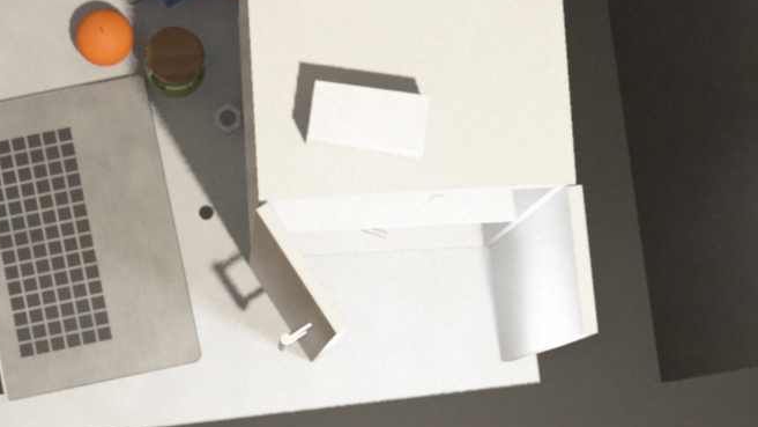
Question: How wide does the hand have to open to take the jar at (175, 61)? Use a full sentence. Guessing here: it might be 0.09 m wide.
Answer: Measured across, the jar at (175, 61) comes to 0.07 m.

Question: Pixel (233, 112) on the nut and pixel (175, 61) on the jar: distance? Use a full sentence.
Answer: Measured in 3D, the distance from pixel (233, 112) on the nut to pixel (175, 61) on the jar is 0.12 m.

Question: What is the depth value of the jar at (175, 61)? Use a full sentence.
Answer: The depth of the jar at (175, 61) is 2.47 m.

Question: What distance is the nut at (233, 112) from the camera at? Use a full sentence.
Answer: Relative to the camera, the nut at (233, 112) sits at a depth of 2.55 m.

